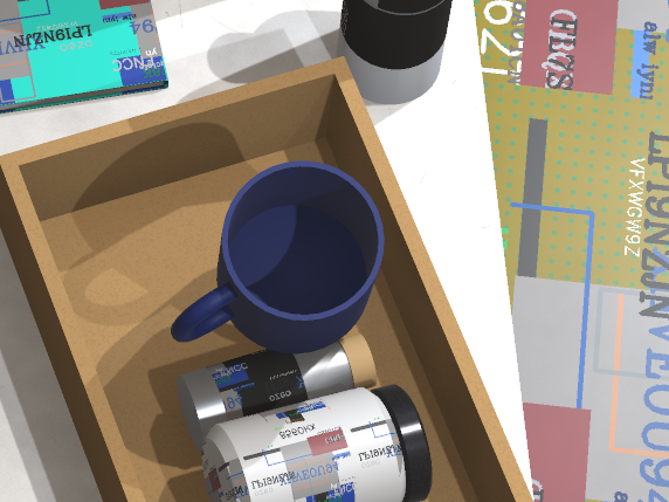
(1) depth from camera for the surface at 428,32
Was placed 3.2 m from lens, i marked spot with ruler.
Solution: 3.2 m, as you mentioned.
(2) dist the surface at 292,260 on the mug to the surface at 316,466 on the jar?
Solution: Straight line: 0.2 m.
